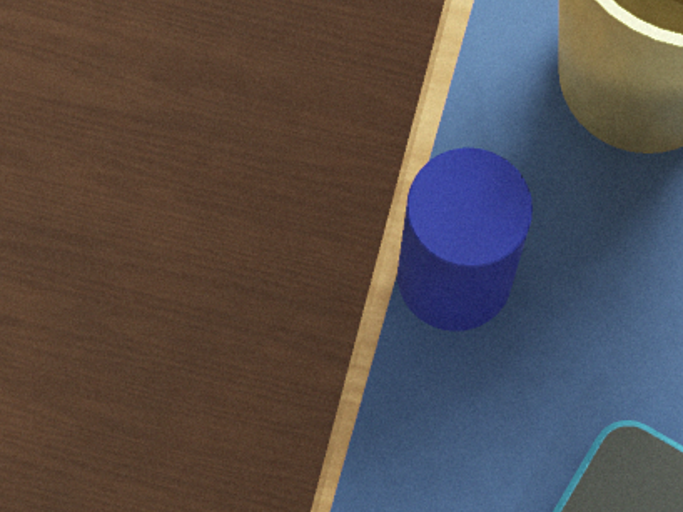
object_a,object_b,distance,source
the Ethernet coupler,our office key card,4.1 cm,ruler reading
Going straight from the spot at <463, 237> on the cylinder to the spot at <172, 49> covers 86.6 cm.
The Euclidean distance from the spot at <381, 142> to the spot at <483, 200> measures 83.2 cm.
